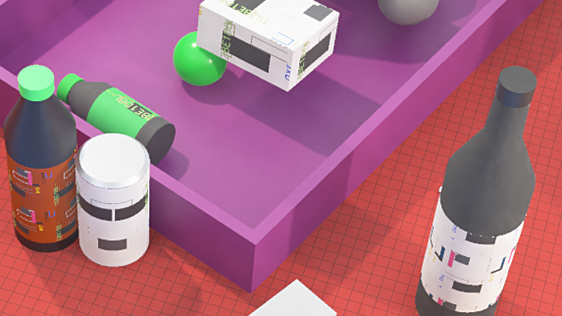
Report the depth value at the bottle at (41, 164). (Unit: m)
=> 1.28
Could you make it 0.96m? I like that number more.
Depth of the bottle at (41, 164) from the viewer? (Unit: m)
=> 1.28
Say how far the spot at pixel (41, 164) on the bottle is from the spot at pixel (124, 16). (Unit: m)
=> 0.35
